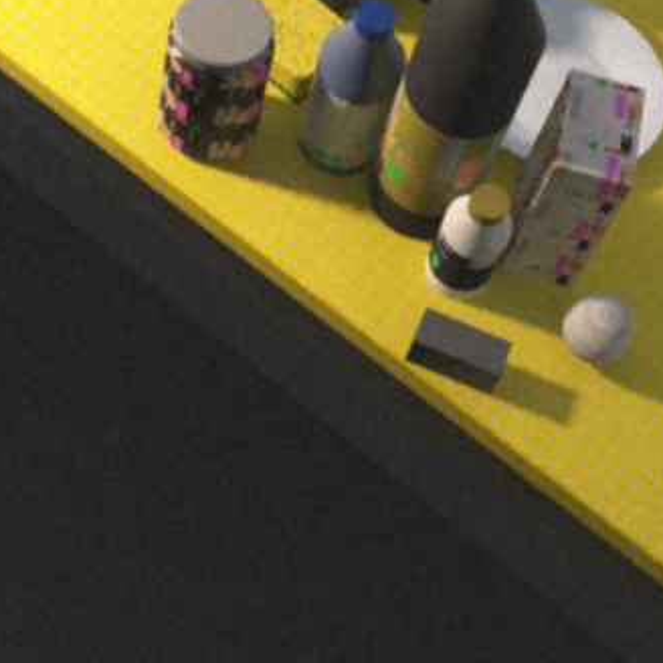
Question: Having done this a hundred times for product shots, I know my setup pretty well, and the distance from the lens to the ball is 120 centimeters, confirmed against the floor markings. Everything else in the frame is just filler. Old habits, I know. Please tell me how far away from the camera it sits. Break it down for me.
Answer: Depth ≈ 120.0 cm (given)
Answer: 120.0 cm
